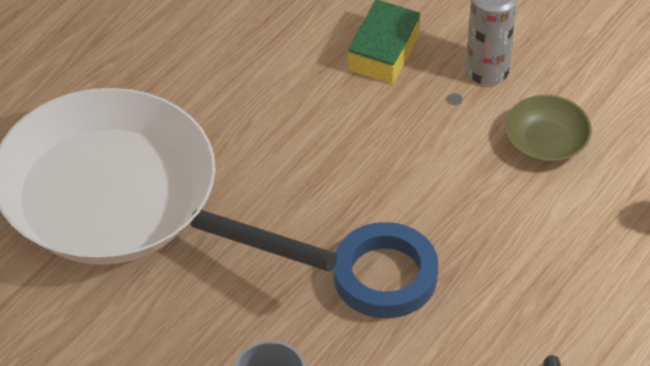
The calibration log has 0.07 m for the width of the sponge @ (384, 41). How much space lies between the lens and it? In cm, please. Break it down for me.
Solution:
Actual span ≈ 7.0 cm (your figure)
Endpoints: (359, 28), (407, 54)
Span in the image = √((407 − 359)² + (54 − 28)²) = 55 px
Focal length ≈ 2040 px
Distance = focal length × actual span ÷ span in the image = 2040 × 7.0 ÷ 55 = 259.6 cm
